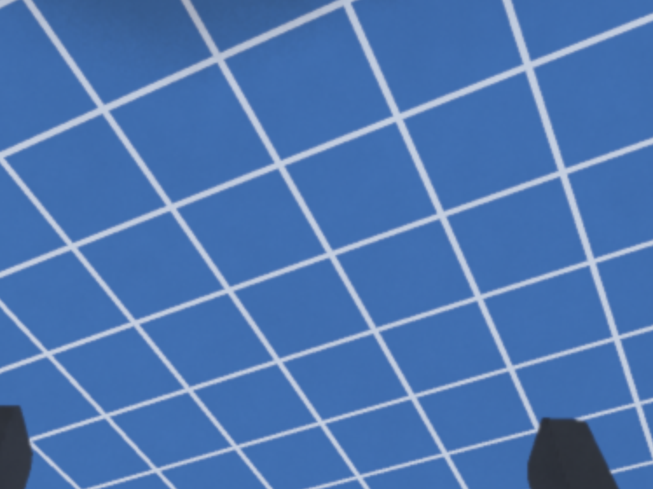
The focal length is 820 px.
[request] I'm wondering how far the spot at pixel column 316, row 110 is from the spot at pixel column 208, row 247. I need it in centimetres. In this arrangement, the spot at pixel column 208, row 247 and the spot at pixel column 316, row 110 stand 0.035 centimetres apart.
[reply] It looks closer to 5.6 centimetres, so I'd double-check that 0.035 centimetres.
